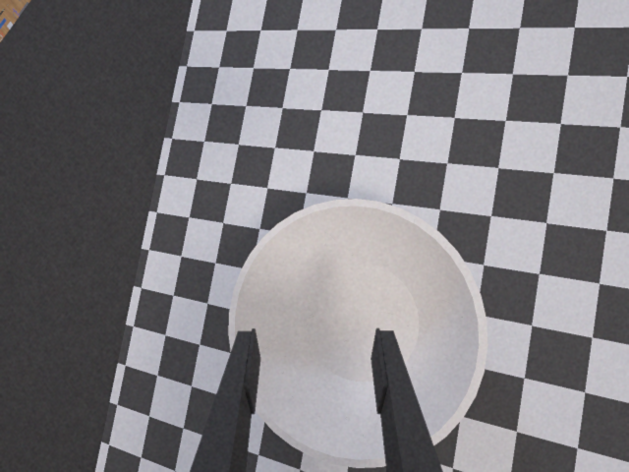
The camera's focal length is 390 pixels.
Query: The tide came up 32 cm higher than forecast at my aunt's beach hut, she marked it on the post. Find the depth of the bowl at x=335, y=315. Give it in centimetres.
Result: 19
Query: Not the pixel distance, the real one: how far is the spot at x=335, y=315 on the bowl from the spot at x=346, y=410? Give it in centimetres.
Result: 4.2
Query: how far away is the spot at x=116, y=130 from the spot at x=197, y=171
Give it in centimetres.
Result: 6.8
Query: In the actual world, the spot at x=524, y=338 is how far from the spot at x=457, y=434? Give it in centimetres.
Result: 5.1
